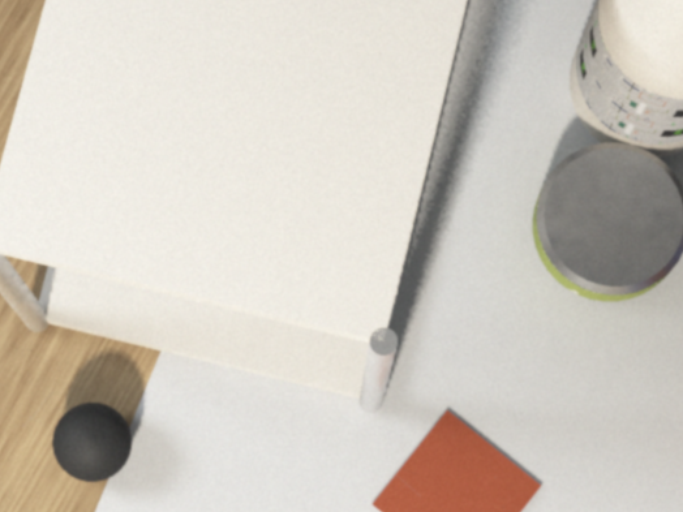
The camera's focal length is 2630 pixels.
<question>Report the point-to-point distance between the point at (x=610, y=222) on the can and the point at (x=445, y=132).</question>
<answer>0.111m</answer>
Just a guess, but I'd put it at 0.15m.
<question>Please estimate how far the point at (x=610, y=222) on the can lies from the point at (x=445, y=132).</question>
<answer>0.111m</answer>
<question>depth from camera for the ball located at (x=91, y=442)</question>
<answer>1.406m</answer>
